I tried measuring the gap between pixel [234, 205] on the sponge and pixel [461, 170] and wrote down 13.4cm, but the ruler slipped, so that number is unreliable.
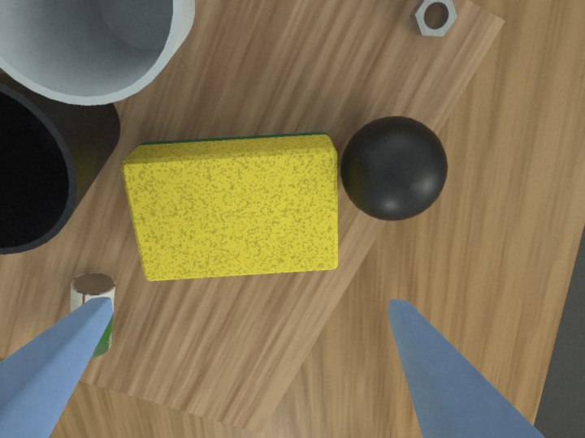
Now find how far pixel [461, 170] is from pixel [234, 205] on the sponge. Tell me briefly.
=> Roughly 14.3cm in a straight line.
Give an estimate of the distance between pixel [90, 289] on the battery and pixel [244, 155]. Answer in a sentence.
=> It comes to 13.5cm.
